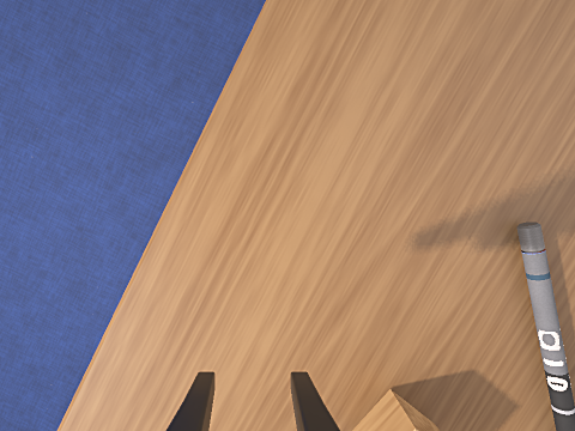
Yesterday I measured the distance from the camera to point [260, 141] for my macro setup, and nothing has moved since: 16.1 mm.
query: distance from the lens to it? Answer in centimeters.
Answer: It looks closer to 16.1 centimetres, so I'd double-check that 16.1 mm.
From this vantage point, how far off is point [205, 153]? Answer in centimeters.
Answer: 15.9 centimetres
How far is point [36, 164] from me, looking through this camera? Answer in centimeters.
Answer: 76.8 centimetres
